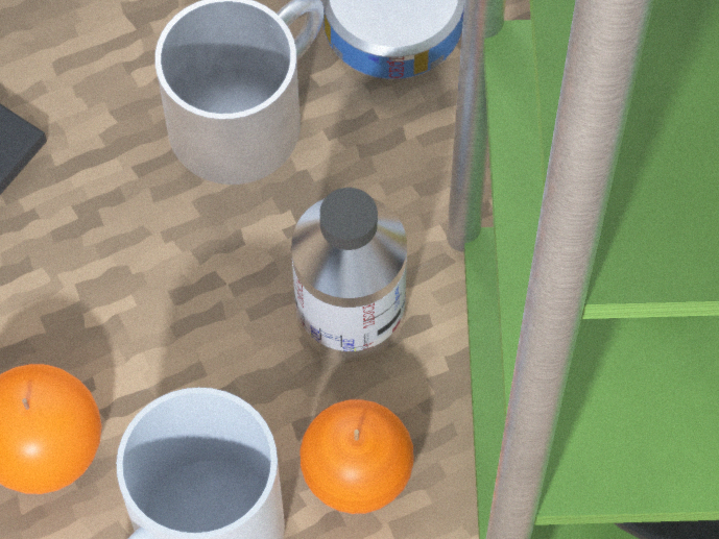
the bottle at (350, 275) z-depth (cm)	111.8
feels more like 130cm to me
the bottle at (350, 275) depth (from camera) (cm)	111.8
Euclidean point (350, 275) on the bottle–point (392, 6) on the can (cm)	21.5
